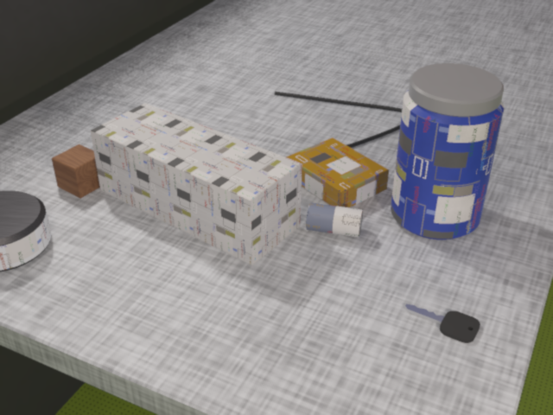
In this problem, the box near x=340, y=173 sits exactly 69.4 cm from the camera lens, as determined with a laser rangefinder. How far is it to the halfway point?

34.7 cm.

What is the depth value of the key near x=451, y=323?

About 55.1 cm.

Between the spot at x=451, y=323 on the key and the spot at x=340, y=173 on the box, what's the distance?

About 20.5 cm.

